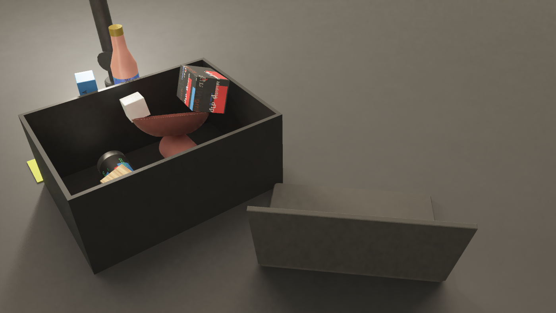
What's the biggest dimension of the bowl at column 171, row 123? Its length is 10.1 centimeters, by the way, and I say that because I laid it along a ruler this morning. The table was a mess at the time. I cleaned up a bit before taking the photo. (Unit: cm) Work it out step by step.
Physical span ≈ 10.1 cm (from the question)
Answer: 10.1 cm
